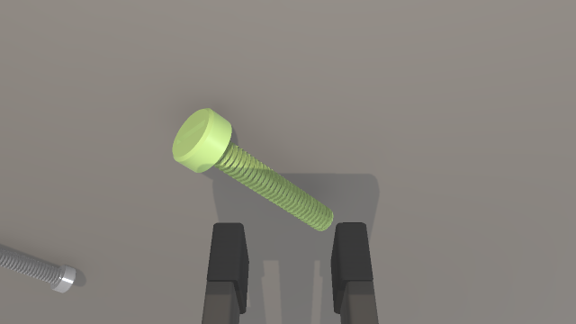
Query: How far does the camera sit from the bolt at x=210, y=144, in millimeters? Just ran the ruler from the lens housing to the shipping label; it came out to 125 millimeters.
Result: Somewhere near 127 millimeters.
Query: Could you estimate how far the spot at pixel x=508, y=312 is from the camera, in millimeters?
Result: It's about 276 millimeters away.
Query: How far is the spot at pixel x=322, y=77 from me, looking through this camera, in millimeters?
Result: About 129 millimeters.
